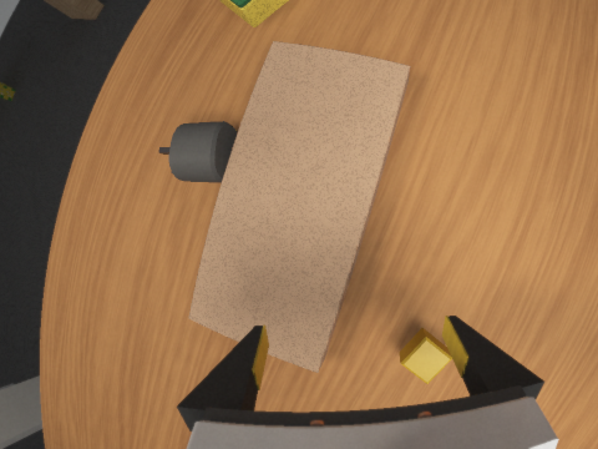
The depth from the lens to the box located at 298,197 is 7.9 in.
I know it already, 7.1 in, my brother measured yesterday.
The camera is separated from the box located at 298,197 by 7.1 in.
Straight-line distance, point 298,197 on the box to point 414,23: 5.8 in.
